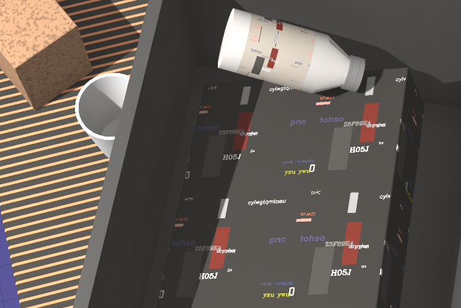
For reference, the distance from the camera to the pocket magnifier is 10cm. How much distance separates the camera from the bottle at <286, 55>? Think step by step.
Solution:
Physical size ≈ 5.1 cm
Edge pixels: (284, 85), (301, 27)
Size in pixels = √((301 - 284)² + (85 - 27)²) = 60 px
Focal length ≈ 1310 px
Depth = focal length · physical size / size in pixels = 1310 · 5.1 / 60 = 111.3 cm
